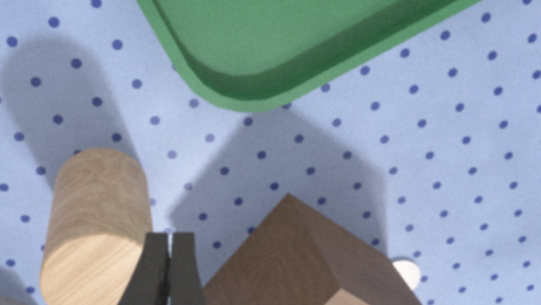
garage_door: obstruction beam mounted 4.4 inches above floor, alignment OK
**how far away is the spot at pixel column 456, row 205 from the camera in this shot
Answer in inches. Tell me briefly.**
It's 10.6 inches away.

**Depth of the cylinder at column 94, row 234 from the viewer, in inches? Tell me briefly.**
That's 6.4 inches.

